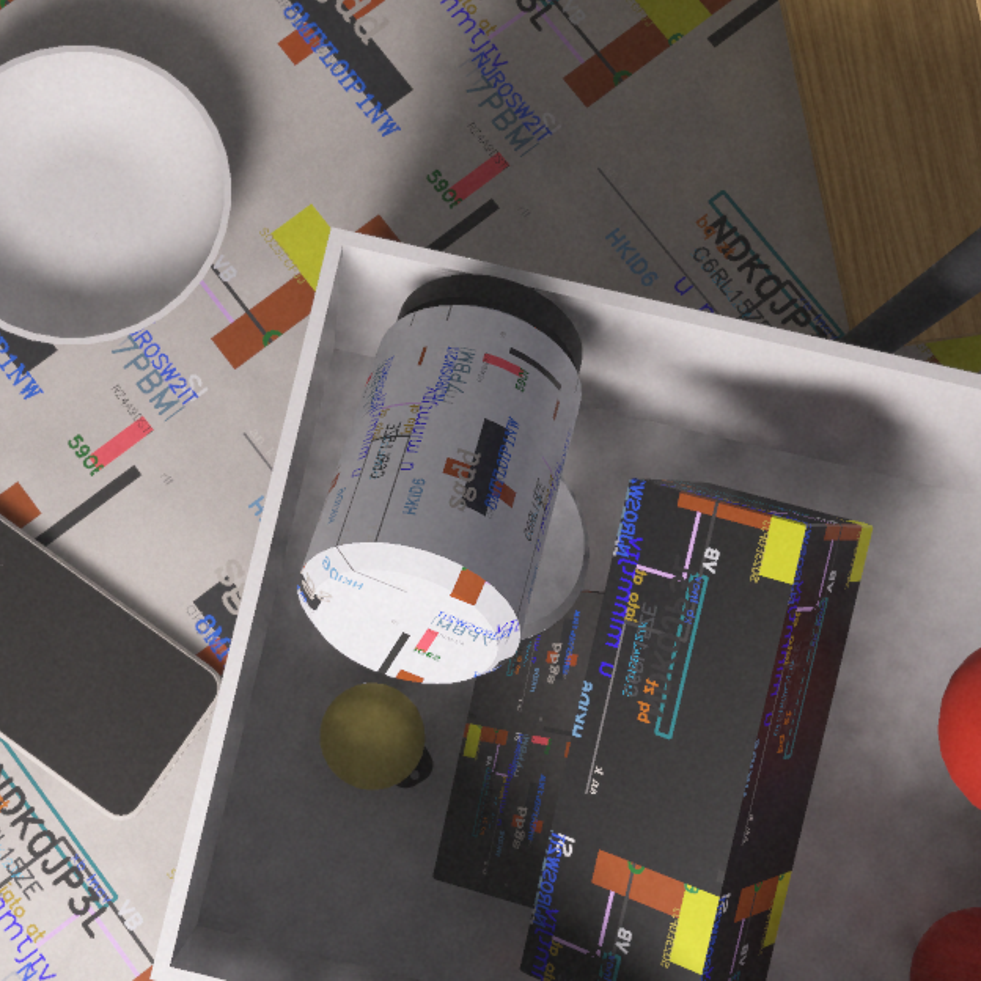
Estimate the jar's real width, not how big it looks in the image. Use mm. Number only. 71
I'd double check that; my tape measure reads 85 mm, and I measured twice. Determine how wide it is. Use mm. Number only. 85
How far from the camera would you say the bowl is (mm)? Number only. 1013
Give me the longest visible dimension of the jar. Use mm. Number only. 169
